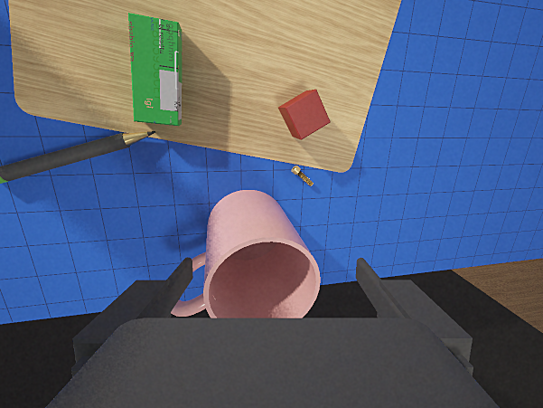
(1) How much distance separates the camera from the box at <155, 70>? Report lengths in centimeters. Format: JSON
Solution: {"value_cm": 18.3}
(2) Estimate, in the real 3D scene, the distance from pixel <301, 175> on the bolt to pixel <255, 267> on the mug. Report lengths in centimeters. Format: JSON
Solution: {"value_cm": 9.8}
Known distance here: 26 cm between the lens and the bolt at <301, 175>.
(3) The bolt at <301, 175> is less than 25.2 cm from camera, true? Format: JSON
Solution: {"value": false}
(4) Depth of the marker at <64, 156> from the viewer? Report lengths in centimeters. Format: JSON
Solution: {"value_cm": 21.1}
